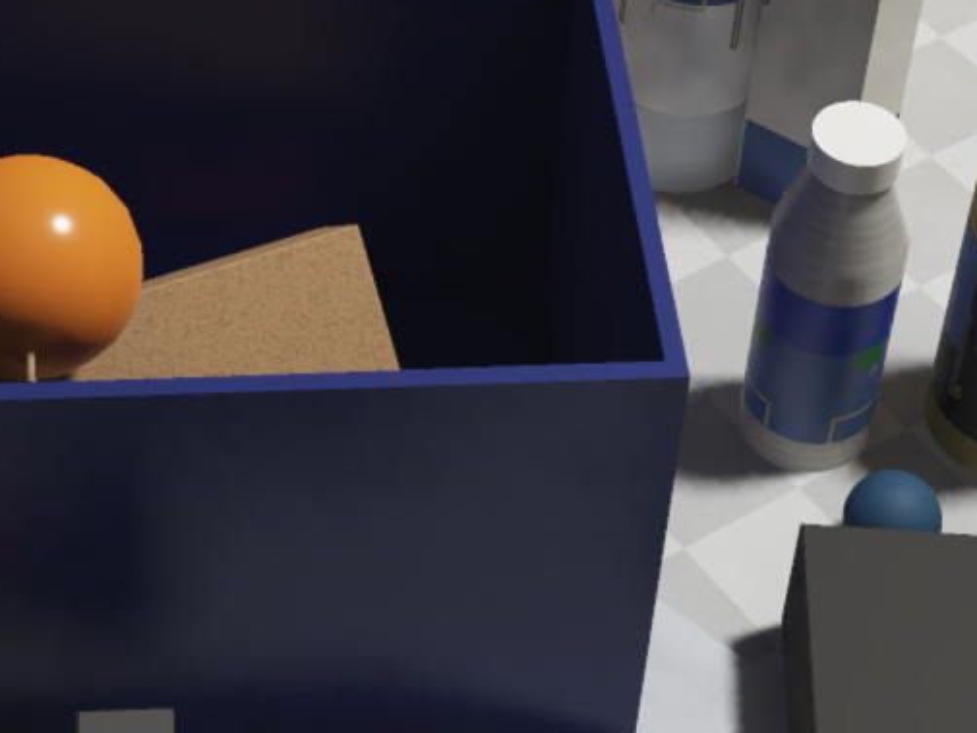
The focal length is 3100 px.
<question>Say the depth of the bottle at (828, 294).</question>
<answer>Roughly 101.5 cm.</answer>
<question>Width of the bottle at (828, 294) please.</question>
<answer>Roughly 4.5 cm.</answer>
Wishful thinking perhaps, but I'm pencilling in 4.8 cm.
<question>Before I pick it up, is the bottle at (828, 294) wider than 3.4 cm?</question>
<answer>Yep.</answer>
